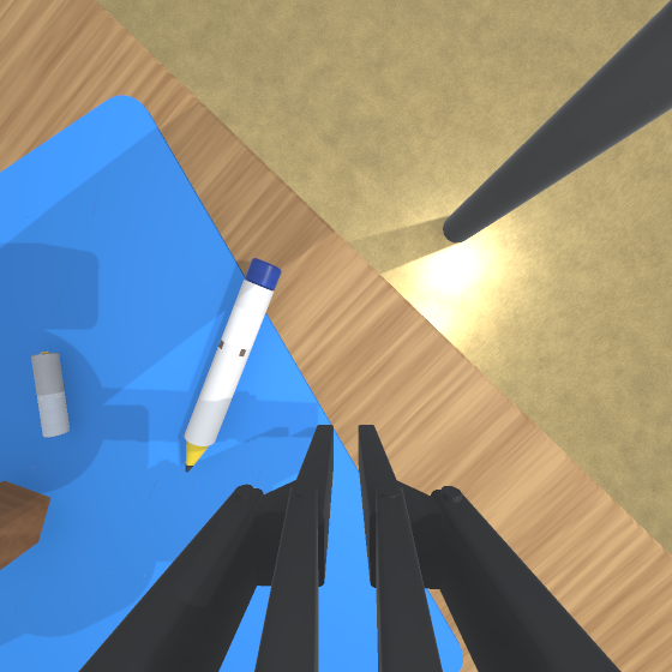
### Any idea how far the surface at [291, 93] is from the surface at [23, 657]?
approx 46.2 inches

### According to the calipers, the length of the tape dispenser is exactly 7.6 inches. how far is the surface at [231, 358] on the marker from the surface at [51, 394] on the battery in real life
Around 4 inches.

